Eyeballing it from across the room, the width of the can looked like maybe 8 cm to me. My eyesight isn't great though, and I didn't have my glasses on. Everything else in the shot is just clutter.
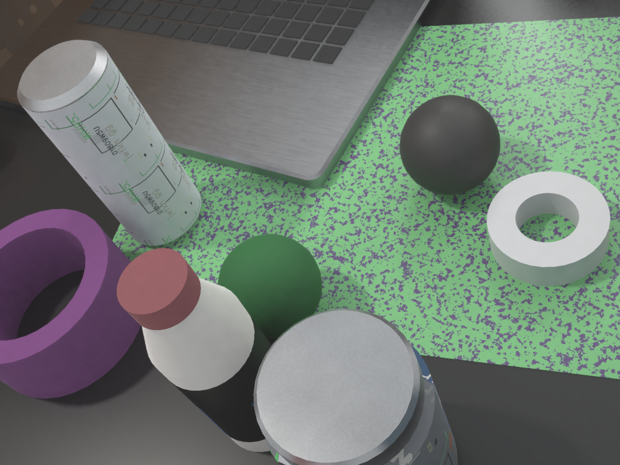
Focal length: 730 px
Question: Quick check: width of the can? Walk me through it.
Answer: Depth ≈ 41.6 cm
Opposite edges: (78, 172), (147, 114)
Apparent span = √((147 − 78)² + (172 − 114)²) = 90 px
True span = depth × apparent span ÷ focal length = 41.6 × 90 ÷ 730 = 5.1 cm
